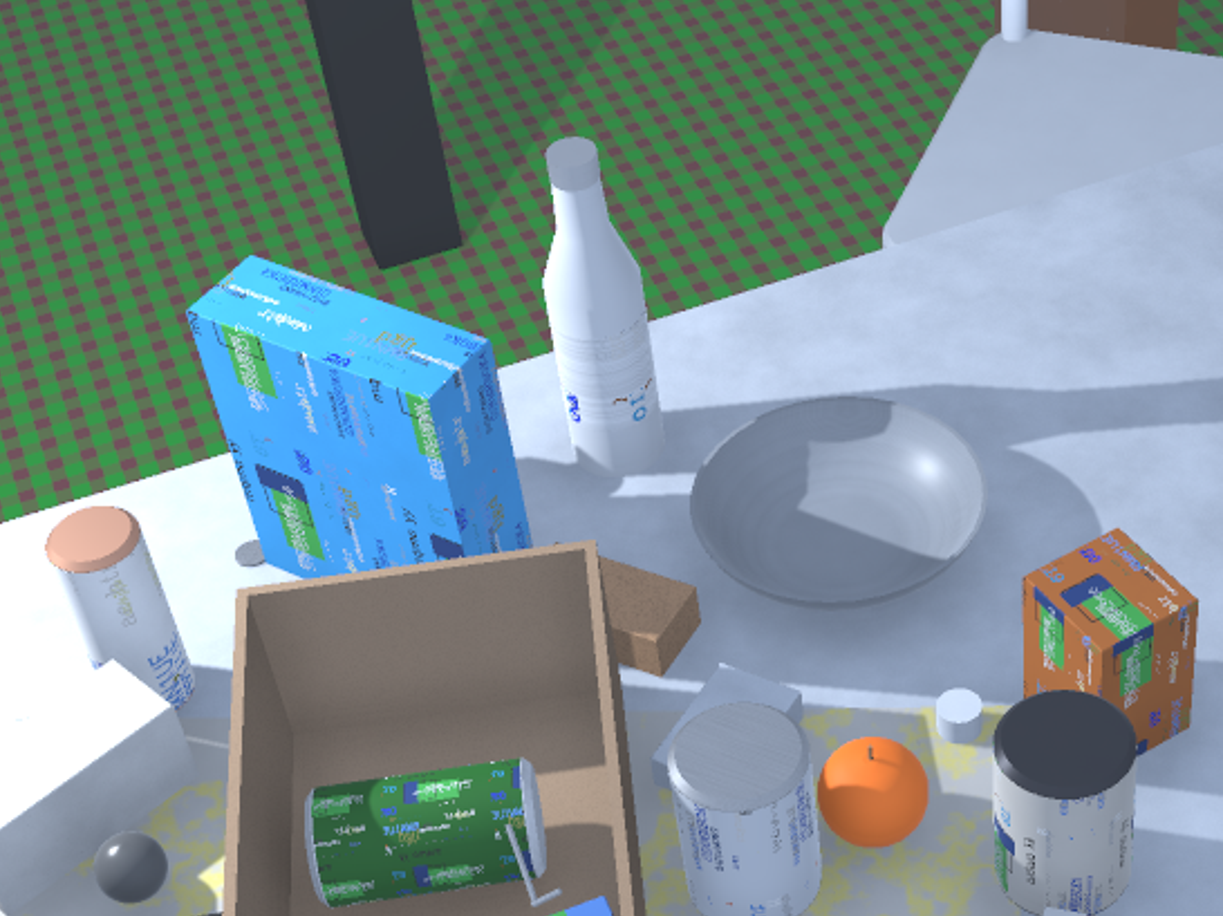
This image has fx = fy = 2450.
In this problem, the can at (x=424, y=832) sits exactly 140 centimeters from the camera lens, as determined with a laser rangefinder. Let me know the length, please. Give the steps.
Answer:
Distance ≈ 140.0 cm (your figure)
Opposite edges: (308, 849), (541, 816)
Apparent size = √((541 - 308)² + (849 - 816)²) = 235 px
Actual size = distance · apparent size / focal length = 140.0 · 235 / 2450 = 13.4 cm
